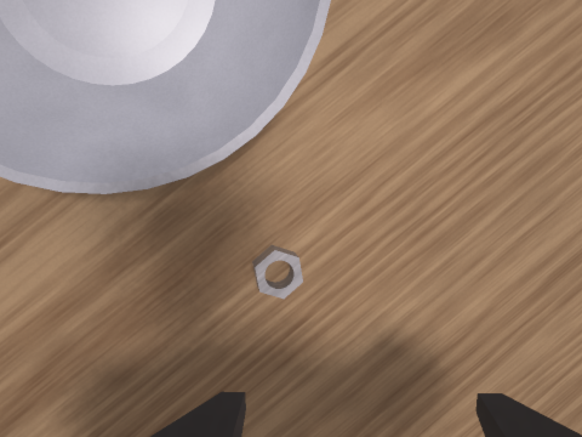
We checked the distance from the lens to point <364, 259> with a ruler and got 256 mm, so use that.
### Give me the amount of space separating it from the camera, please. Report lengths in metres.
0.256 meters

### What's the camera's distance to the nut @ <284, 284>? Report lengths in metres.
about 0.244 meters

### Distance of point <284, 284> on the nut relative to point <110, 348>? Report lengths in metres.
about 0.079 meters

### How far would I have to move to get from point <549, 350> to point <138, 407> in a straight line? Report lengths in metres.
about 0.205 meters

